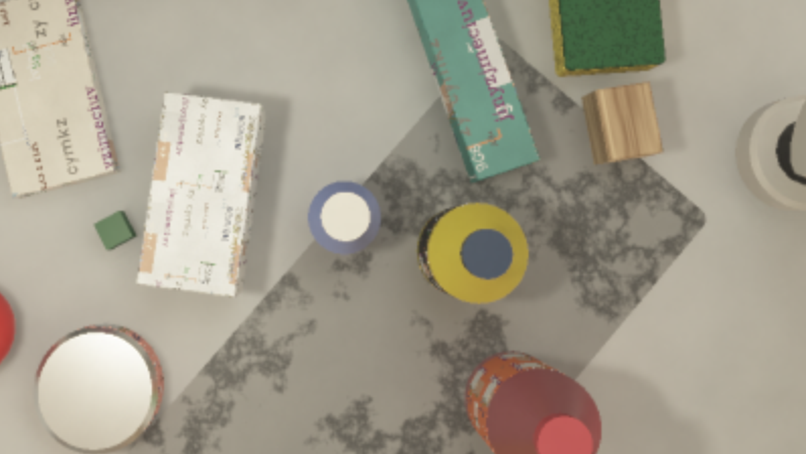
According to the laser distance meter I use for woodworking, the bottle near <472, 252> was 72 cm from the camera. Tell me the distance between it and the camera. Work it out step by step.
Distance from the camera = 72.0 cm (as stated)
No estimate is needed, so the answer is 72.0 cm.
